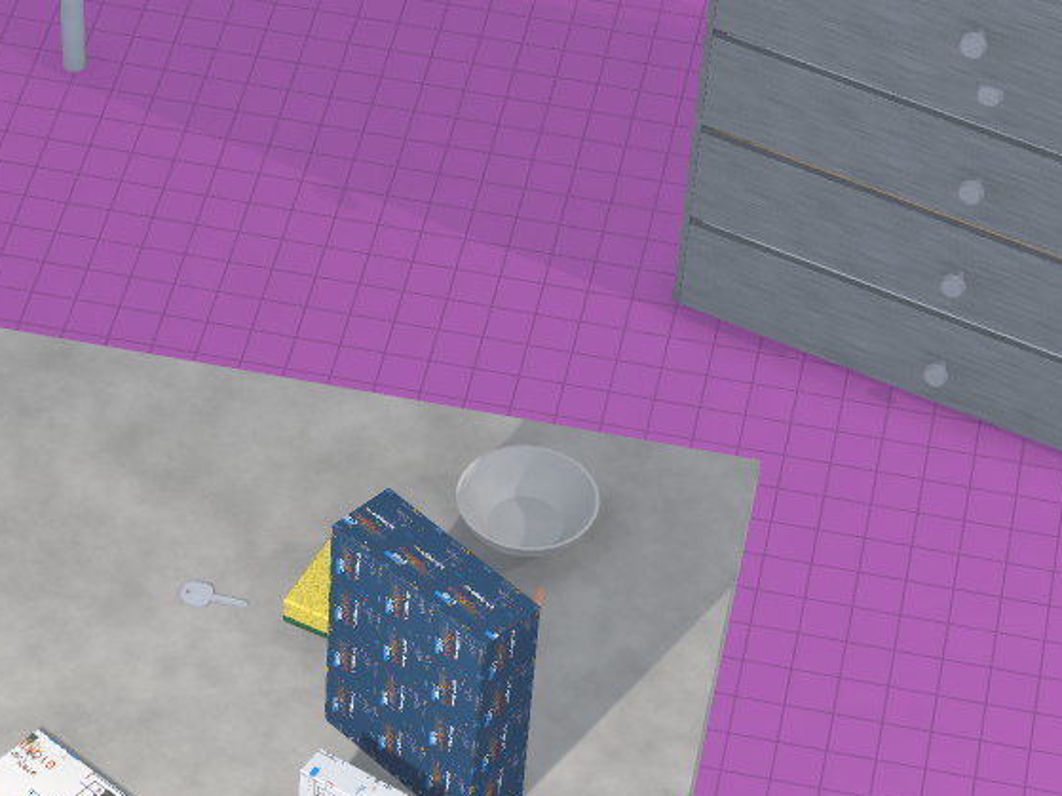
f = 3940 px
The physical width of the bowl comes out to 12 cm.
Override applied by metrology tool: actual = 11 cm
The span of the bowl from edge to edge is 11 cm.
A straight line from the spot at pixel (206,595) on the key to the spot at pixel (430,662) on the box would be 29 cm long.
